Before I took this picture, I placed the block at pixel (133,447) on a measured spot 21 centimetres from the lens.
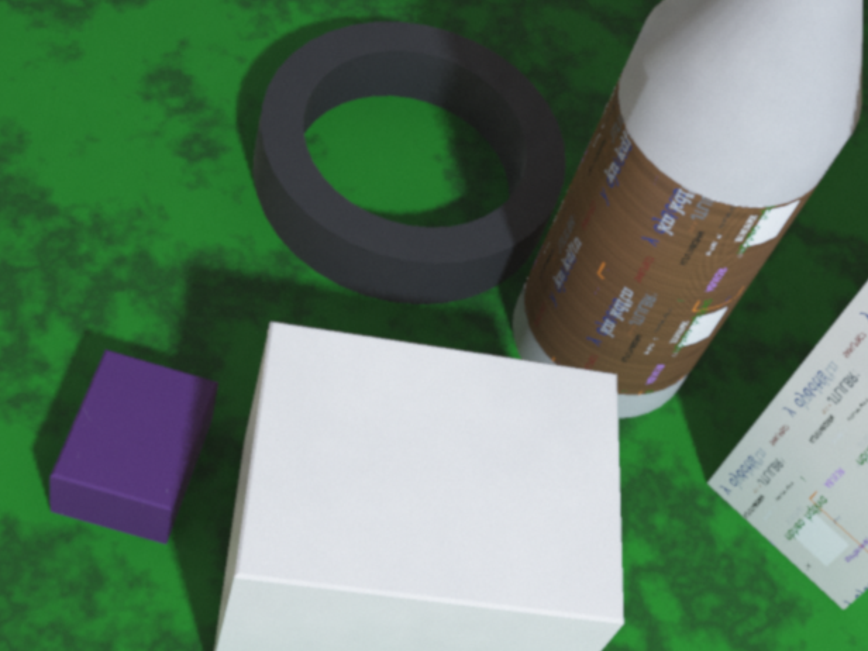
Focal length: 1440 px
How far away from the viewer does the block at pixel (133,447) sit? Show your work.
Distance from the camera = 21.0 cm, as given
So the depth is 21.0 cm.
